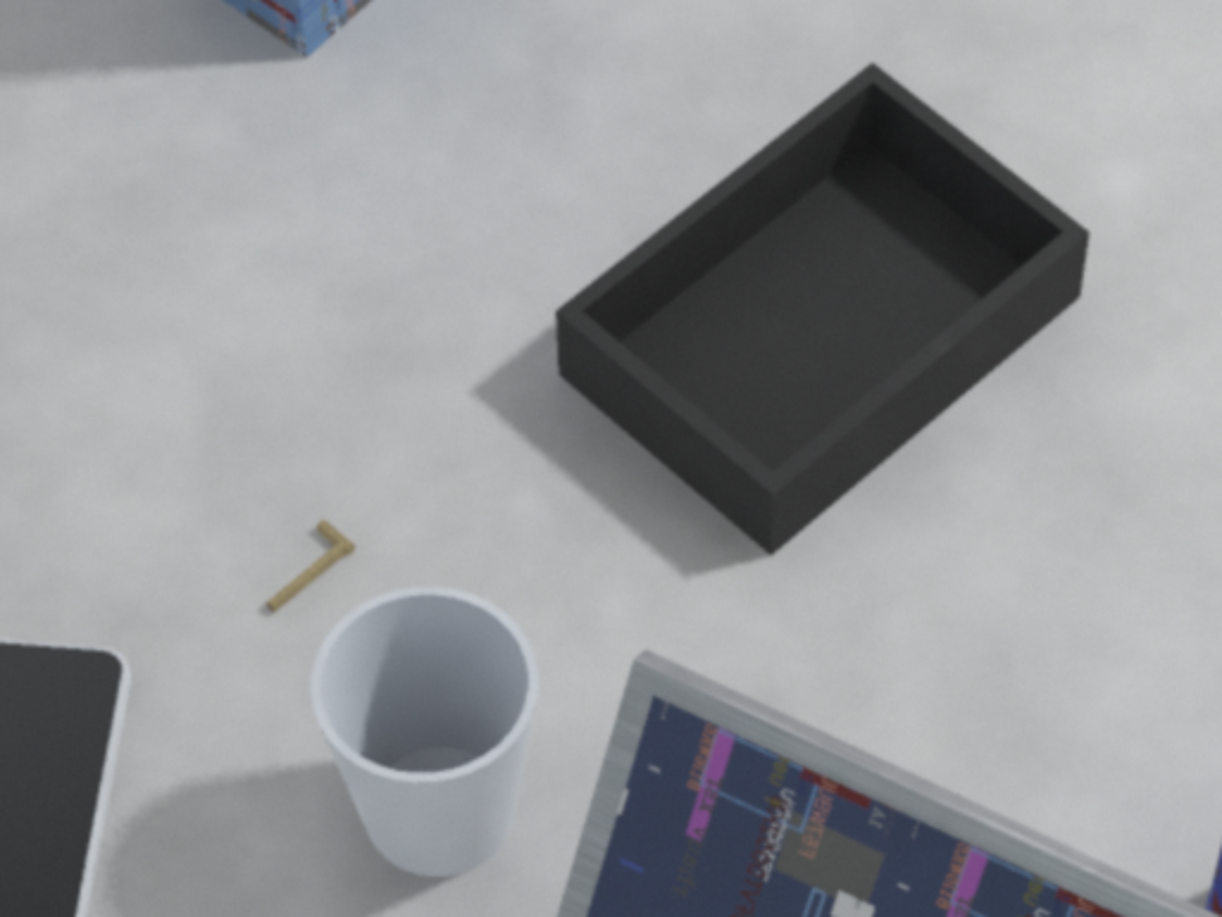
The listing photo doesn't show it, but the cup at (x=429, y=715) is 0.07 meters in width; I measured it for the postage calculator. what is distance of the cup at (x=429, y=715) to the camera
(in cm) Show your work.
Actual span ≈ 7.0 cm (given)
Edge pixels: (342, 769), (538, 682)
Apparent span = √((538 - 342)² + (769 - 682)²) = 214 px
Focal length ≈ 3860 px
Distance from the camera = focal length × actual span / apparent span = 3860 × 7.0 / 214 = 126.3 cm
